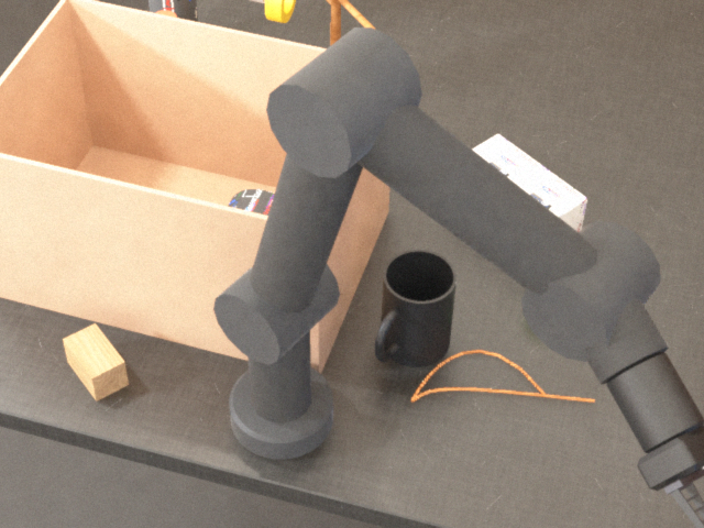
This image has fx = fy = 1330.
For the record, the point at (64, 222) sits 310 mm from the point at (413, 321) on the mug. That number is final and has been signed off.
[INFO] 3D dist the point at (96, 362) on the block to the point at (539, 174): 454 mm
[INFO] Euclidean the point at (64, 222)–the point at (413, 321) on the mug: 310 mm
